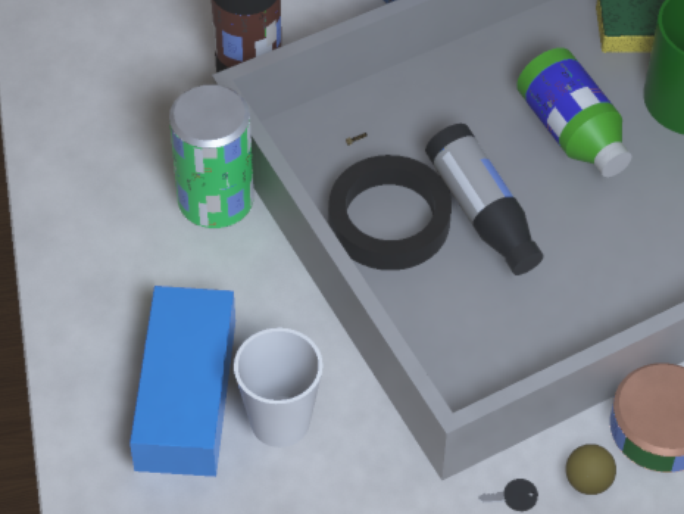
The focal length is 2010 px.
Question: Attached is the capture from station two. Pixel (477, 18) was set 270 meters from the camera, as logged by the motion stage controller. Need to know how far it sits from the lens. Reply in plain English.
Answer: I think there's been a mix-up: it looks like 1.84 meters, not 270 meters.

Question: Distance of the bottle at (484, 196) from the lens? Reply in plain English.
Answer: About 1.68 meters.

